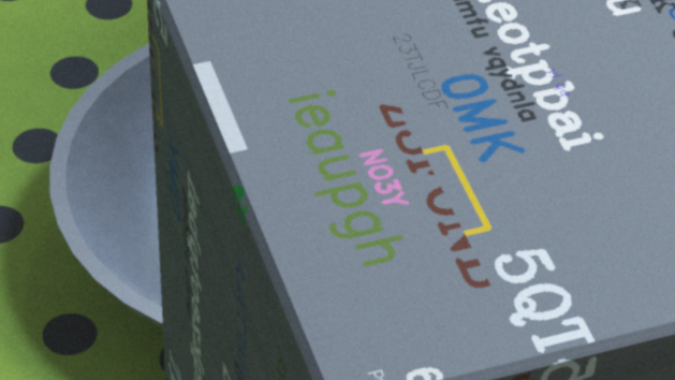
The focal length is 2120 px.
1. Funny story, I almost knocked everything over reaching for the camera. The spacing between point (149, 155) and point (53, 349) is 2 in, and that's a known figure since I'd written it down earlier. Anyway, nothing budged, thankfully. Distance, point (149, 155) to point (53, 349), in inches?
2 in
